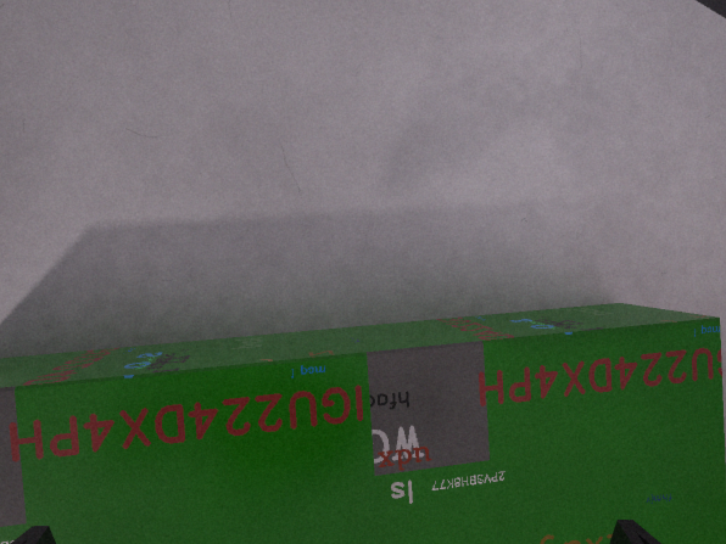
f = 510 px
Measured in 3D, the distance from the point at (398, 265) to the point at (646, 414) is 0.094 m.
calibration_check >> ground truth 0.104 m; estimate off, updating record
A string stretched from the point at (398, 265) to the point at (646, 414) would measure 0.104 m.
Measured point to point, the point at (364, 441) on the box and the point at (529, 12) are 0.19 m apart.
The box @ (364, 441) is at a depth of 0.159 m.
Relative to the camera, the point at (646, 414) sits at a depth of 0.174 m.
